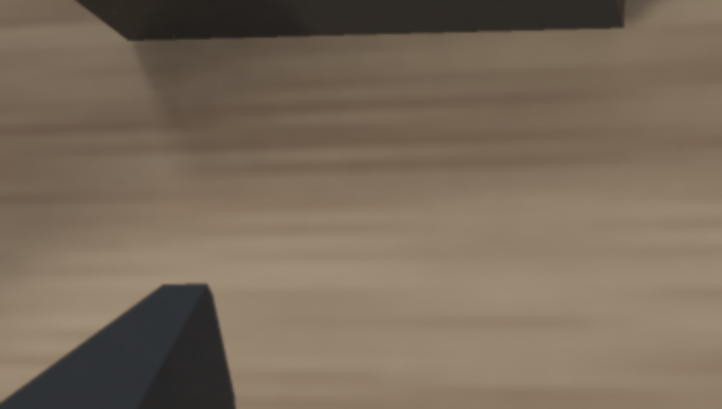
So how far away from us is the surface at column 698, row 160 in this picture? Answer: Close to 146 mm.
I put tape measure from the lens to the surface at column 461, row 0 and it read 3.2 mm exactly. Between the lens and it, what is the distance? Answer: Roughly 151 mm. The 3.2 mm figure must have the wrong number or unit.
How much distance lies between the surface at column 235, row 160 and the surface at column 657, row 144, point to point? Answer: approx 63 mm
